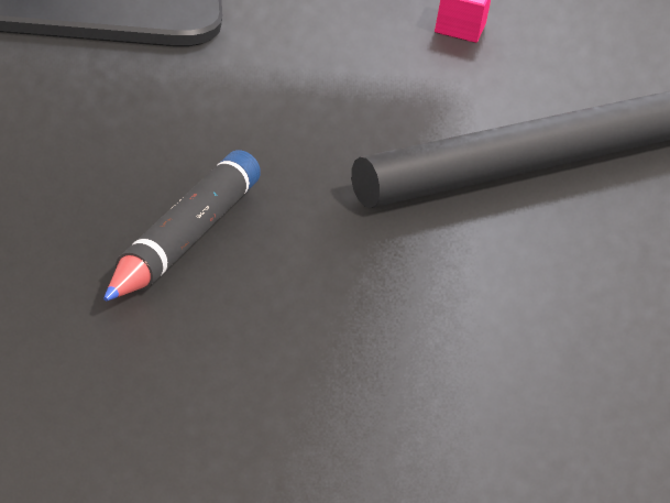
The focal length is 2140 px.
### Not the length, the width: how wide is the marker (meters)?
0.018 m.

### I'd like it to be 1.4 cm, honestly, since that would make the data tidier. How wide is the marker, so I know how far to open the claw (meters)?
0.018 m.

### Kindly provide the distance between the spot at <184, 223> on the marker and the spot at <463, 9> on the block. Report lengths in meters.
0.275 m.

